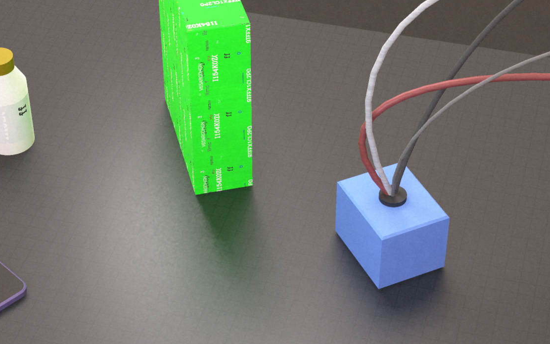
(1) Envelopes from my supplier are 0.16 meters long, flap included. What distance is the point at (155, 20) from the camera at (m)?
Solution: about 1.59 meters
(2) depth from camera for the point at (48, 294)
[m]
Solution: about 1.25 meters
